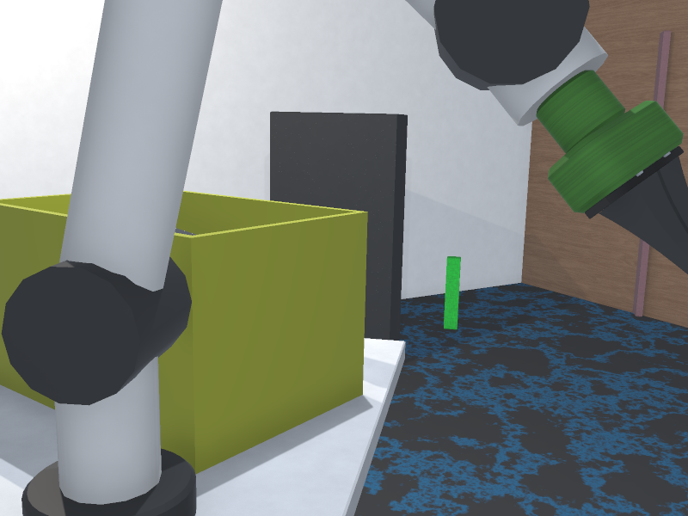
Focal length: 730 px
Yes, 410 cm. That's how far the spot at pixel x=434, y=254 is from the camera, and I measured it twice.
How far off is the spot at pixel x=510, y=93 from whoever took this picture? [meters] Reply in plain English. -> The depth at the spot at pixel x=510, y=93 is 0.499 m.
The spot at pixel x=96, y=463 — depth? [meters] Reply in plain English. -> Relative to the camera, the spot at pixel x=96, y=463 sits at a depth of 0.525 m.
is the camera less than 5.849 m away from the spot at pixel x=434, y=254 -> Yes.
